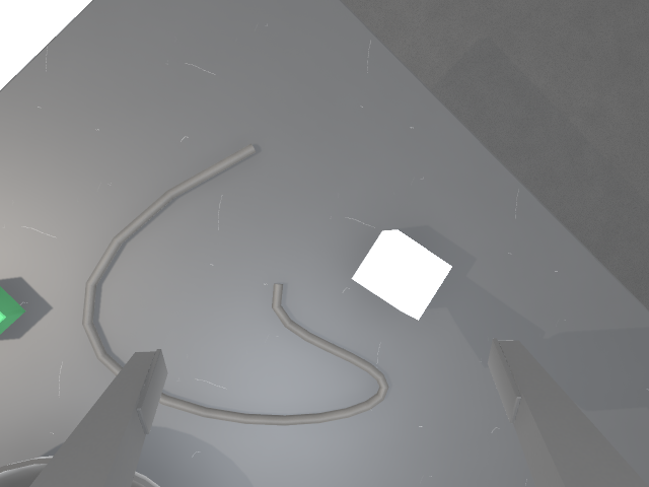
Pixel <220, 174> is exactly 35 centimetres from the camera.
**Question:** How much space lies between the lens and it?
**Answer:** 35 centimetres

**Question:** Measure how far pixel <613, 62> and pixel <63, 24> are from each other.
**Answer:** 120.9 centimetres

